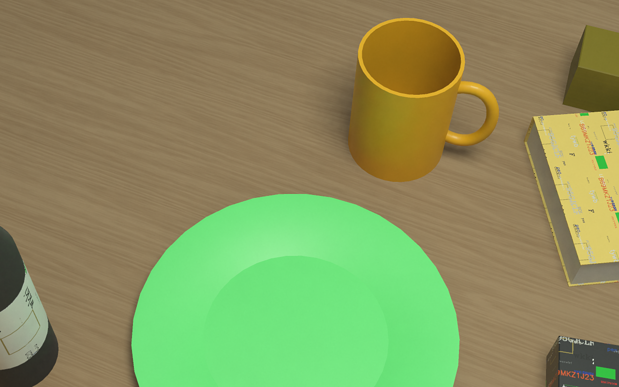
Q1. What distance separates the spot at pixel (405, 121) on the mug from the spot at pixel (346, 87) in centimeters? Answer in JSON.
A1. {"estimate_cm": 13.8}

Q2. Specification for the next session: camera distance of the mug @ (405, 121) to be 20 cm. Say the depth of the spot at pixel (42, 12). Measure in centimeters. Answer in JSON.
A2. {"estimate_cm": 89}

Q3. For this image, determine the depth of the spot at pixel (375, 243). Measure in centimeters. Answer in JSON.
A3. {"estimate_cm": 74.5}

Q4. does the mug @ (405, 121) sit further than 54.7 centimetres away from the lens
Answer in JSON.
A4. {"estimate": true}

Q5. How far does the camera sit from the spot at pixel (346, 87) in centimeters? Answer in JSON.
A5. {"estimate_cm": 85.2}

